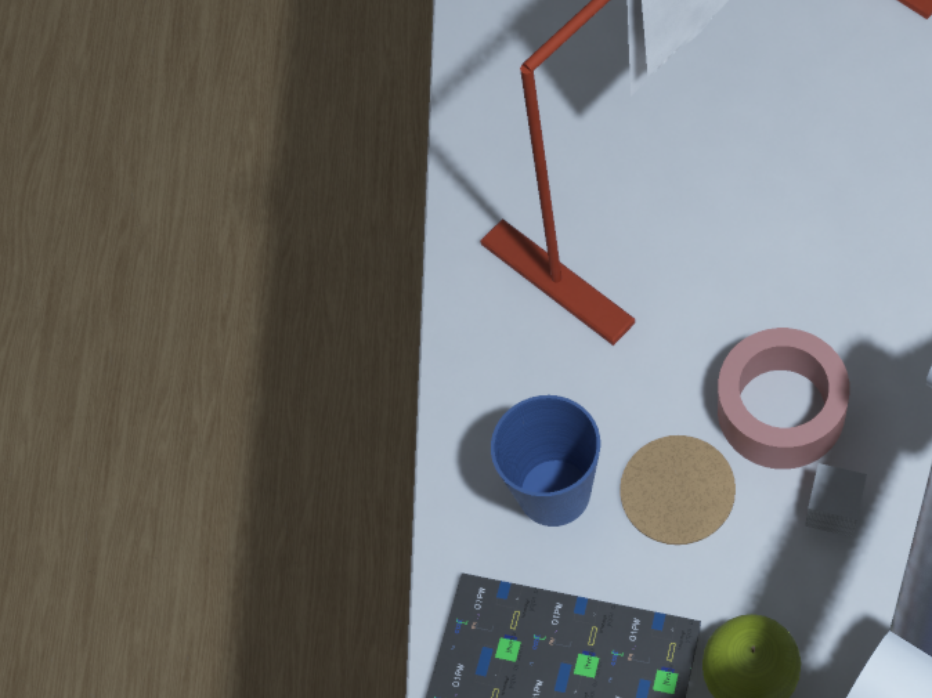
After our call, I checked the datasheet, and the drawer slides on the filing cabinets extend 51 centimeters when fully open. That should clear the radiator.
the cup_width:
9 centimeters
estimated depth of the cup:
145 centimeters
